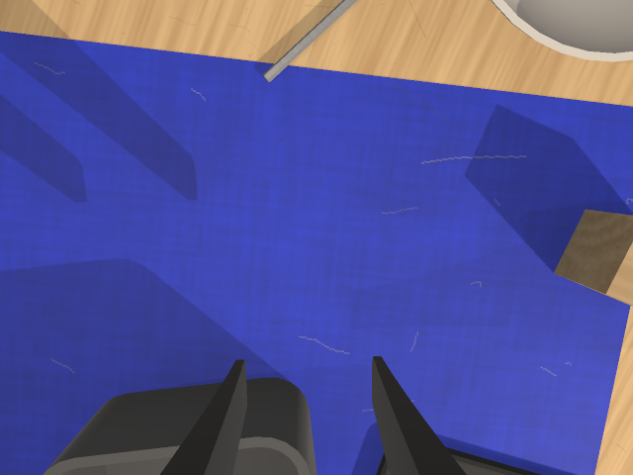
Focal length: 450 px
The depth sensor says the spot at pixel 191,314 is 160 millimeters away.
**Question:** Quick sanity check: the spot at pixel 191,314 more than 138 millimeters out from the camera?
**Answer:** yes

